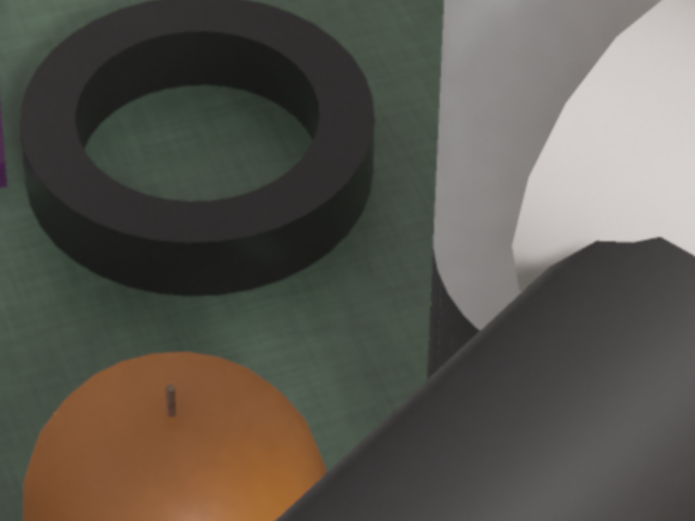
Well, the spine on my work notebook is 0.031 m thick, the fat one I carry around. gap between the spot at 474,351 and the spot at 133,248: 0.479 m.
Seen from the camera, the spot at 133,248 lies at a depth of 1.107 m.
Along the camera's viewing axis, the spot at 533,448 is 0.618 m out.
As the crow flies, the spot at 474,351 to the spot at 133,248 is 0.479 m.
